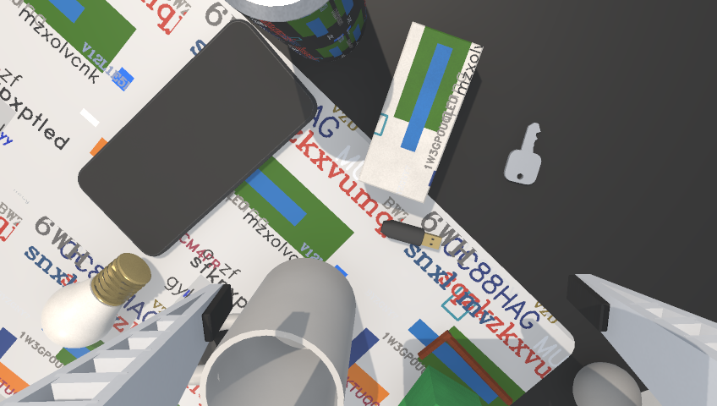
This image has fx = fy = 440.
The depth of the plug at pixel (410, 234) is 0.284 m.
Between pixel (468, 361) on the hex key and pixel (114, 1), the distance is 0.331 m.
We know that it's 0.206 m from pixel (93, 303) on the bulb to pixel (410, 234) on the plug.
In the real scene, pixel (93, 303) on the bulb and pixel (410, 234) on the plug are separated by 0.206 m, point to point.
